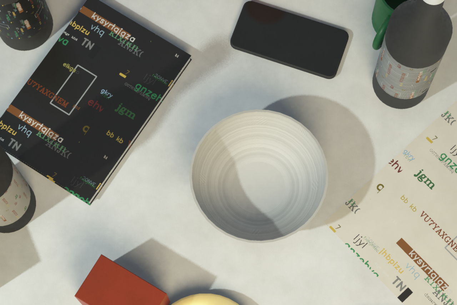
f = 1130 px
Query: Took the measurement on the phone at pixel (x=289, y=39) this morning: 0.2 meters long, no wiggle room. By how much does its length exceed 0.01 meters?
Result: That comes to 0.19 meters.
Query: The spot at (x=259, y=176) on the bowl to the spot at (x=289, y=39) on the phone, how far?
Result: It comes to 0.26 meters.
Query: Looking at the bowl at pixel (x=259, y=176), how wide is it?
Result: 0.23 meters wide.
